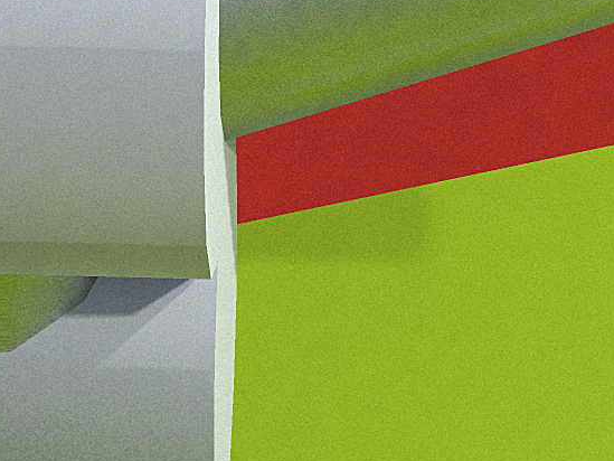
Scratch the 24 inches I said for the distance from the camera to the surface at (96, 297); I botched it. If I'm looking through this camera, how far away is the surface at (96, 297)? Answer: 23 inches.
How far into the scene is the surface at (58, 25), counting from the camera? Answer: 21 inches.
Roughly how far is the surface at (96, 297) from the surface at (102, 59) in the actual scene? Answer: 3 inches.
